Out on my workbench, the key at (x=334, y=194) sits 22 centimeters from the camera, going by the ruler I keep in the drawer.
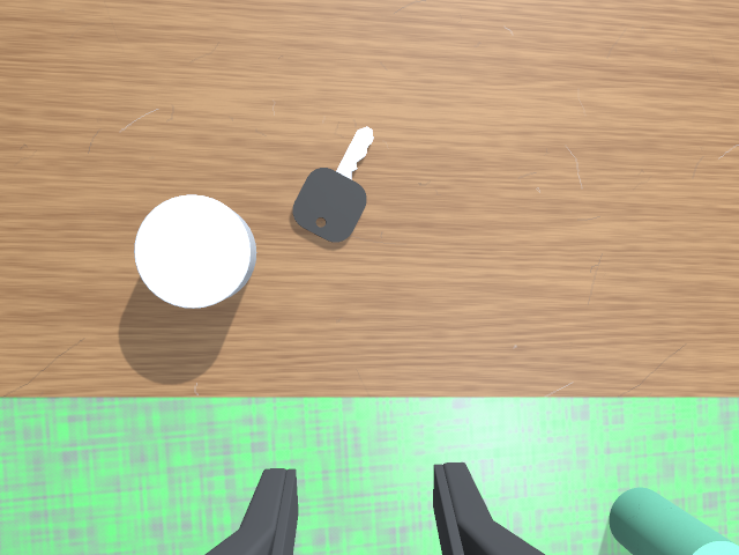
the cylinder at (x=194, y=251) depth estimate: 19.1 centimeters
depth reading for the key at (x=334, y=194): 22 centimeters
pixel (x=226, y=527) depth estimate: 22.2 centimeters
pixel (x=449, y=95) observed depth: 22.7 centimeters
